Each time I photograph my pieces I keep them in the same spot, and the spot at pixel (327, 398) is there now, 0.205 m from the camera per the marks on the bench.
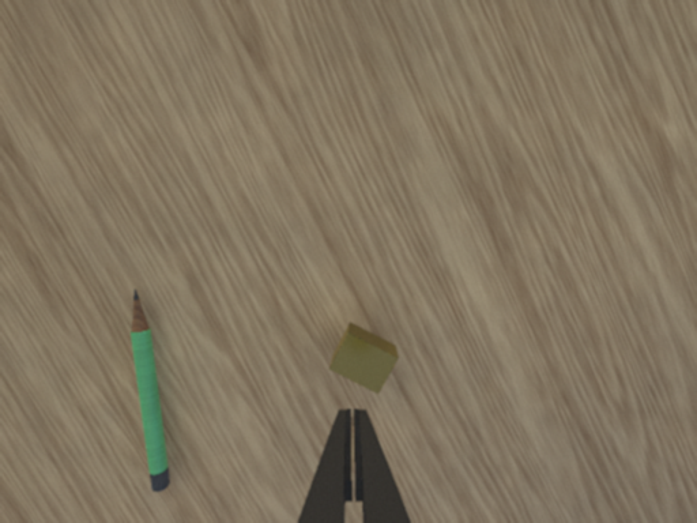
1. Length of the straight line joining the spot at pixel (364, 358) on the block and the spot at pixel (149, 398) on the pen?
0.131 m
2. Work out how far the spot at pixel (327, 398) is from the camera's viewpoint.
0.205 m
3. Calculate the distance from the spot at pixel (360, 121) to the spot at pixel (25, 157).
0.194 m
